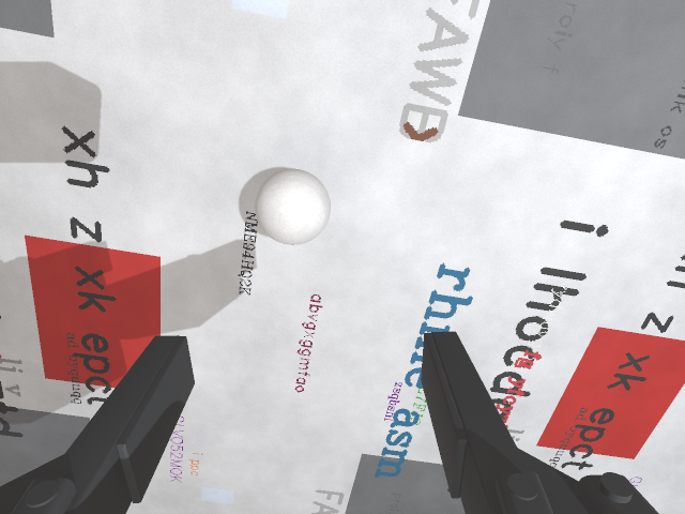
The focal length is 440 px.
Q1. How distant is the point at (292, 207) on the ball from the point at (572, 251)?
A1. 0.184 metres.

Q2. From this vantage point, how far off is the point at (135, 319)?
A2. 0.31 metres.

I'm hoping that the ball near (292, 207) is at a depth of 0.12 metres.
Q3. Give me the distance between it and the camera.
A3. 0.229 metres.

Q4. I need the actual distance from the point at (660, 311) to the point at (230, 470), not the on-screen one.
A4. 0.353 metres.

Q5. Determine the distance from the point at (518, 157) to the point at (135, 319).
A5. 0.273 metres.

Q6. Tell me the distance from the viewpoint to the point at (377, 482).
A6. 0.382 metres.

